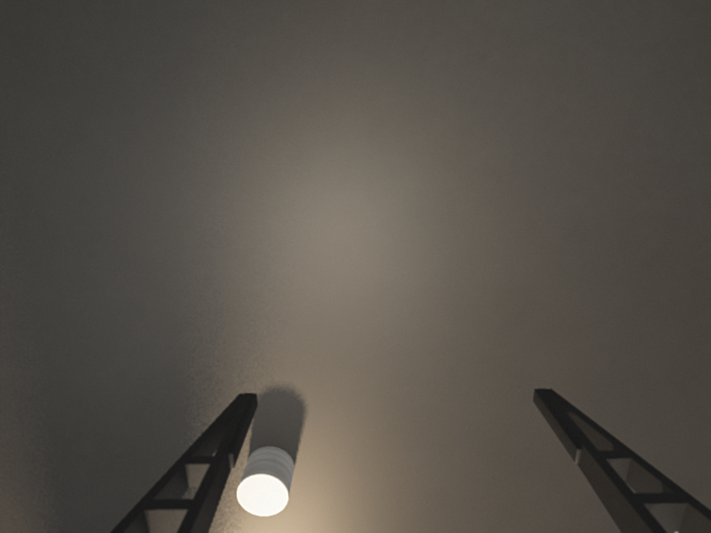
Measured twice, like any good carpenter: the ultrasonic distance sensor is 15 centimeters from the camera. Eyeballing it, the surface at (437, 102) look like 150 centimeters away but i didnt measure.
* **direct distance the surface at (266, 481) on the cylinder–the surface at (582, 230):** 22 centimeters
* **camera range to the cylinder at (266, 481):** 23 centimeters
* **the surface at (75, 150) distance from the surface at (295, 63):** 12 centimeters
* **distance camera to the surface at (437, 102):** 20 centimeters
